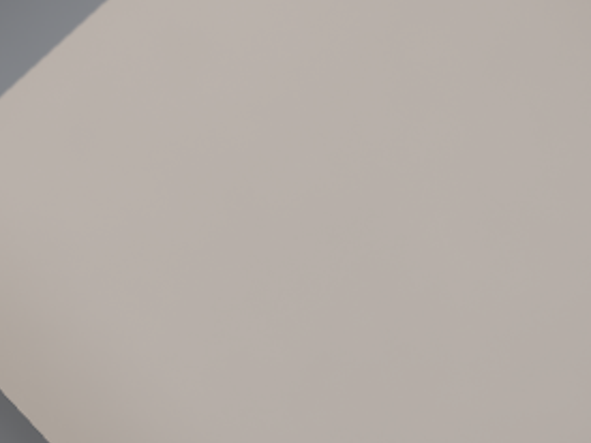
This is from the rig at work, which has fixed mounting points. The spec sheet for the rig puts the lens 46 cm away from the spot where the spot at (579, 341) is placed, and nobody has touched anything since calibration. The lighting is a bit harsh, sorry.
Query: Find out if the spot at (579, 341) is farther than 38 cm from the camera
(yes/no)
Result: Yes.
